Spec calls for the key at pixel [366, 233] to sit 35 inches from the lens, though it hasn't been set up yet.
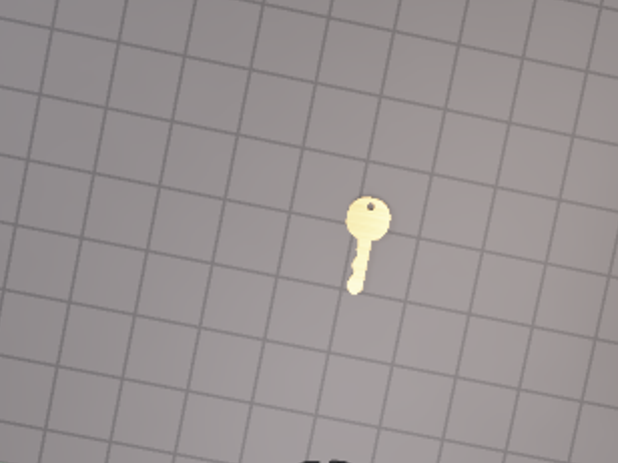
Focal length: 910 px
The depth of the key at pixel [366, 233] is 17.8 inches.
